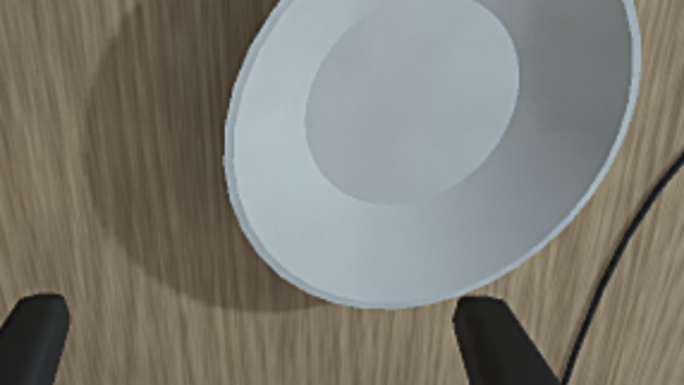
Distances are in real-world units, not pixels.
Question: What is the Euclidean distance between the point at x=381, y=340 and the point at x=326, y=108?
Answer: 4.7 inches.

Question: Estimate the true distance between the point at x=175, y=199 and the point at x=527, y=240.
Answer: 5.2 inches.

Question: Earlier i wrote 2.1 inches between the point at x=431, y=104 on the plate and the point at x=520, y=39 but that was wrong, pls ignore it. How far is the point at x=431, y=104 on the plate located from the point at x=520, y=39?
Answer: 1.5 inches.

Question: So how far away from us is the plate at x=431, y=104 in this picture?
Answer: 9.1 inches.

